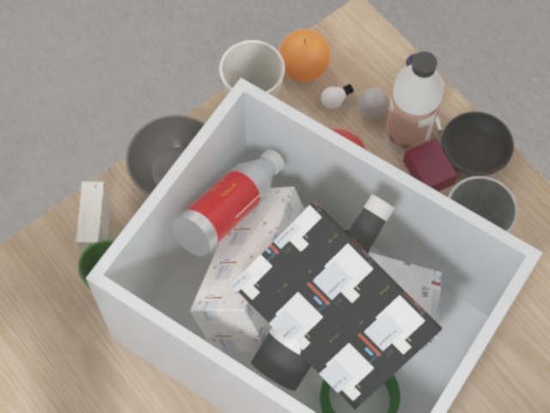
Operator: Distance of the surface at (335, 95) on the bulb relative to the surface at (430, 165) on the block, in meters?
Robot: 0.16
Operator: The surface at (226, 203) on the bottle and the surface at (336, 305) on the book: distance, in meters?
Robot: 0.19
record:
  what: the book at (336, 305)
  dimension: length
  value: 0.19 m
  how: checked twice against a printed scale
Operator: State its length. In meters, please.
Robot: 0.19
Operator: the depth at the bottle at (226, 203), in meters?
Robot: 1.28
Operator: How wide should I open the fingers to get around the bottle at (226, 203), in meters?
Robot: 0.05
